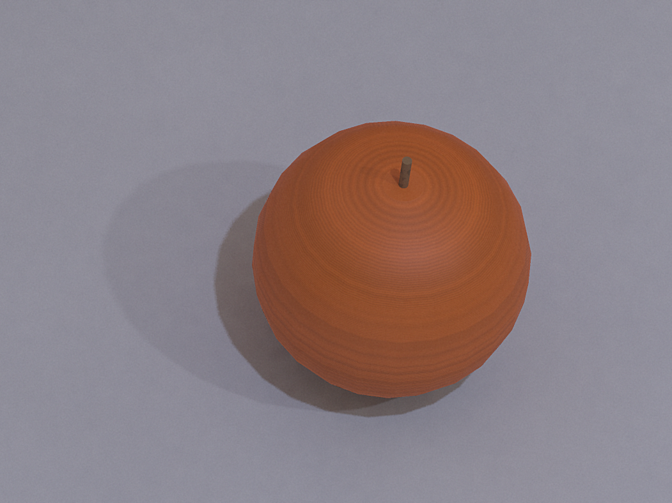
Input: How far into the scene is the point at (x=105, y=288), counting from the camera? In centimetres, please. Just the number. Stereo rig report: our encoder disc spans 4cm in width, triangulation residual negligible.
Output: 83.7
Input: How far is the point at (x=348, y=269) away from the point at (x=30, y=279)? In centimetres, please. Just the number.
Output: 10.6
